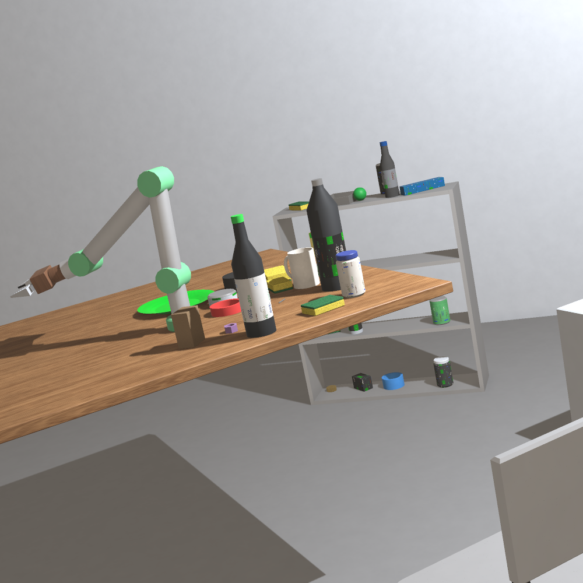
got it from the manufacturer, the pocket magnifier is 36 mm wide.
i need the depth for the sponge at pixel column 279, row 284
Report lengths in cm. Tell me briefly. The sponge at pixel column 279, row 284 is at a depth of 272 cm.
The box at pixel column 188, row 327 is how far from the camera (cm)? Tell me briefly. The camera sees the box at pixel column 188, row 327 at a depth of 230 cm.
